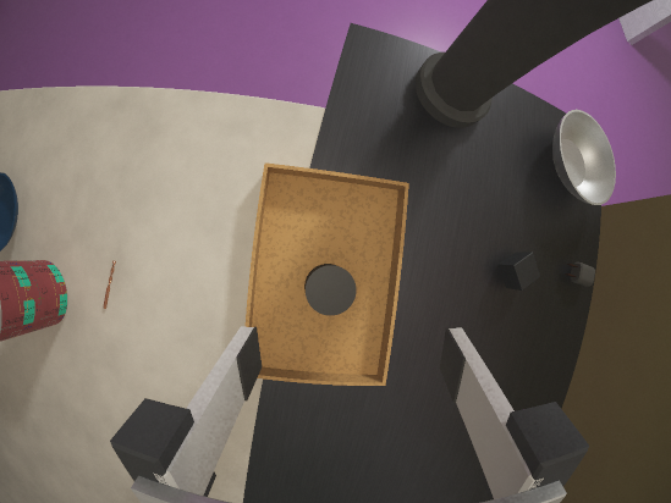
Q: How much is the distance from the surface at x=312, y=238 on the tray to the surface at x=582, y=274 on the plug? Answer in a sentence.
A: The Euclidean distance from the surface at x=312, y=238 on the tray to the surface at x=582, y=274 on the plug measures 13.1 inches.
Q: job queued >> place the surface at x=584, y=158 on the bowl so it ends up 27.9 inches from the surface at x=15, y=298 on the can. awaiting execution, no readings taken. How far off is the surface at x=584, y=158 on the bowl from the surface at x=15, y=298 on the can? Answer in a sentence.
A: A straight line from the surface at x=15, y=298 on the can to the surface at x=584, y=158 on the bowl would be 26.3 inches long.
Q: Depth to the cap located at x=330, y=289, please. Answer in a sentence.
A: The cap located at x=330, y=289 has a depth from the camera of 10.2 inches.
